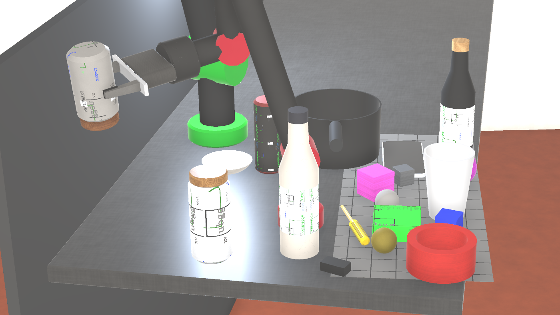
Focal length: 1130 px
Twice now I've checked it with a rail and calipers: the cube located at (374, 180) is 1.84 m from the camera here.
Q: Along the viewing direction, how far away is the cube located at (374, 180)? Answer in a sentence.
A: The camera is 1.84 m from the cube located at (374, 180).
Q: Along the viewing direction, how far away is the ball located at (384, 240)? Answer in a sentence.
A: The camera is 1.67 m from the ball located at (384, 240).
